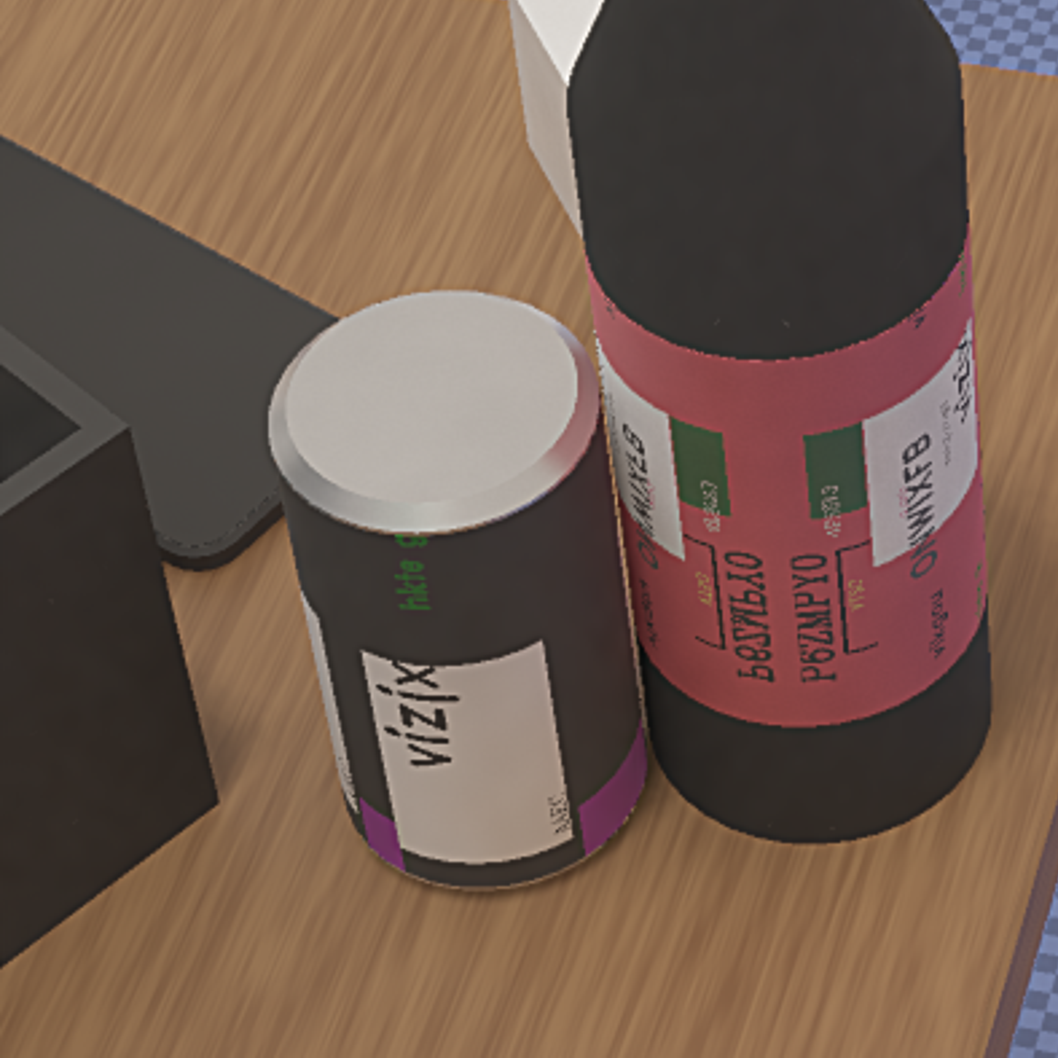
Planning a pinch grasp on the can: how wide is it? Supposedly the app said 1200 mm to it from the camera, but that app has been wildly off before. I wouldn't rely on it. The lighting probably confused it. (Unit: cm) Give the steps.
Distance from the camera ≈ 93.1 cm
Edges: (308, 621), (621, 559)
Size in pixels = √((621 - 308)² + (621 - 559)²) = 319 px
Focal length ≈ 4590 px
Real size = distance from the camera × size in pixels / focal length = 93.1 × 319 / 4590 = 6.5 cm
